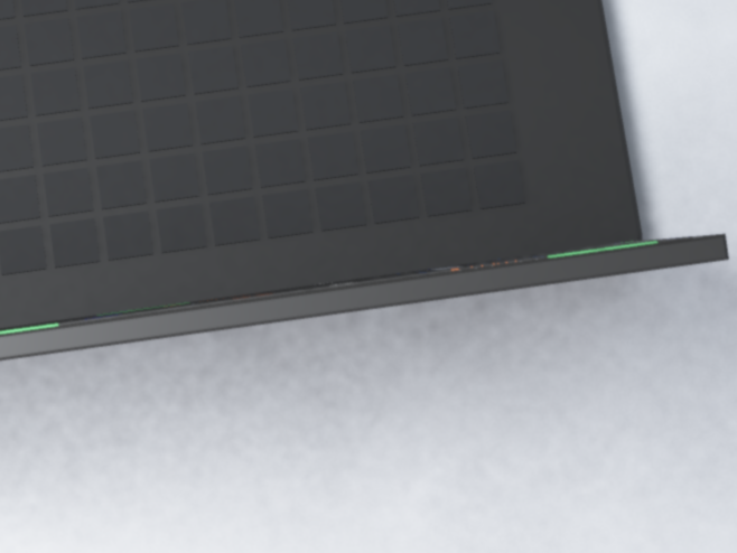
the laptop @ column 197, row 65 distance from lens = 1358 millimeters
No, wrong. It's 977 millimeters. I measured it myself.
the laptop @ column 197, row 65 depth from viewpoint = 977 millimeters
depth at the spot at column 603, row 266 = 814 millimeters
